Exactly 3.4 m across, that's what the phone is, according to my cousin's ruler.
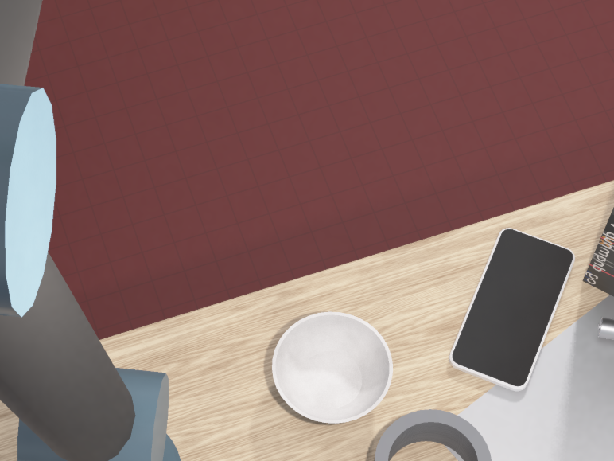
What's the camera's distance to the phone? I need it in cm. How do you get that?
3.4 m can't be right, so I'll go by the picture.
Actual size: about 7.2 cm
Opposite edges: (474, 294), (549, 323)
Size in the image = sqrt((549 - 474)^2 + (323 - 294)^2) = 80 px
Focal length: about 1520 px
Depth = focal length * actual size / size in the image = 1520 * 7.2 / 80 = 136.8 cm
